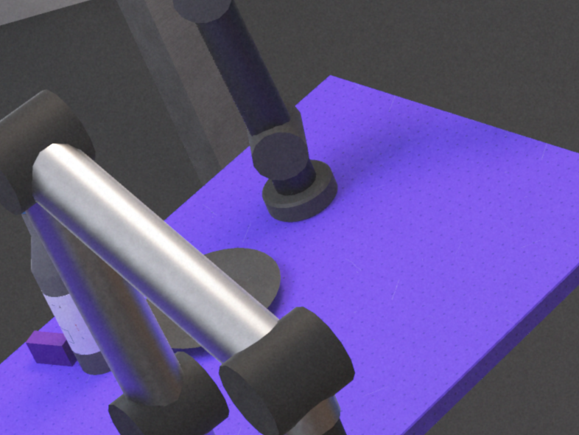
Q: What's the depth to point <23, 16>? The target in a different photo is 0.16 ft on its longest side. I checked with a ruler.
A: It's roughly 22.7 ft from the lens.
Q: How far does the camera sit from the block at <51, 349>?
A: The block at <51, 349> sits about 14.1 ft away.
